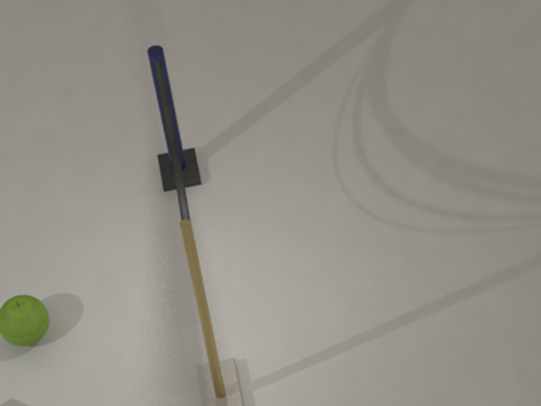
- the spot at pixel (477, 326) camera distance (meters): 2.3
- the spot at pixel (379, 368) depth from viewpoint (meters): 2.3
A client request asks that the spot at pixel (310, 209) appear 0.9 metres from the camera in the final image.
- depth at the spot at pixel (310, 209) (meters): 2.5
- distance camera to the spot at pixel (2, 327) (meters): 2.3
